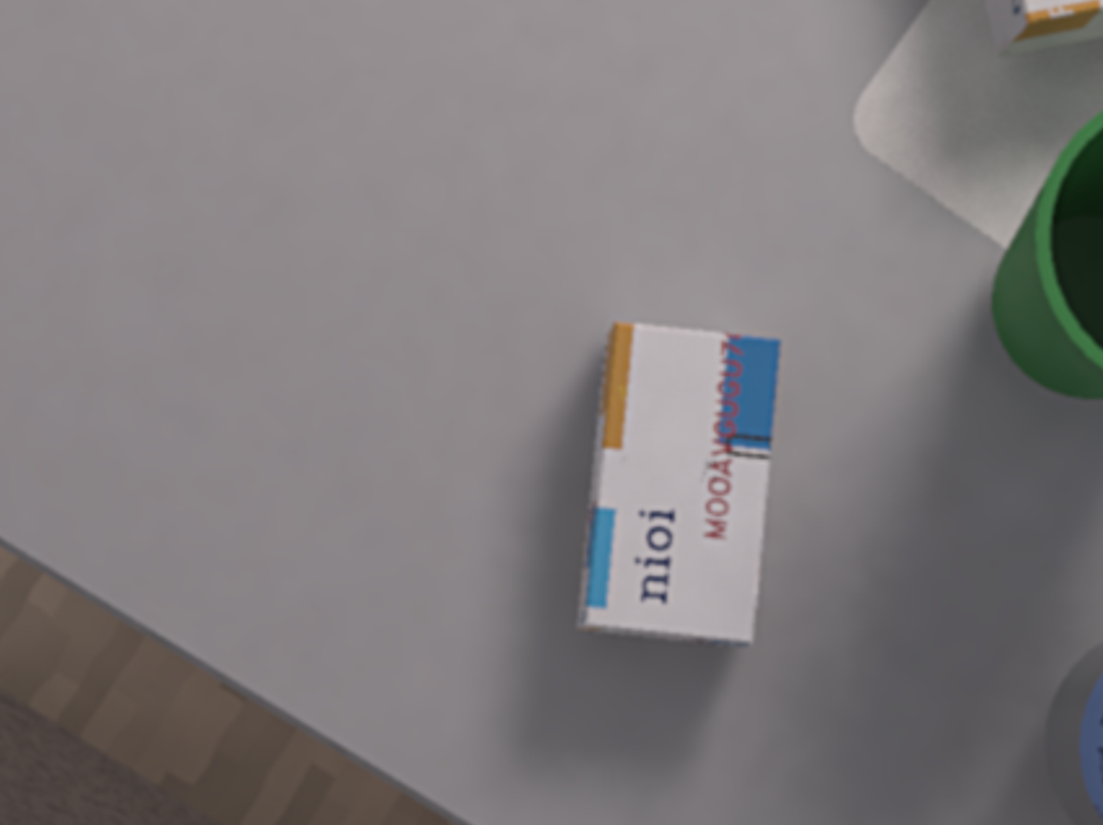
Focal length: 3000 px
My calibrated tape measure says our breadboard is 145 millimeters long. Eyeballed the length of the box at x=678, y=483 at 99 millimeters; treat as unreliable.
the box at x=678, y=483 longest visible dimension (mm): 74
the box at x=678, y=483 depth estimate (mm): 722
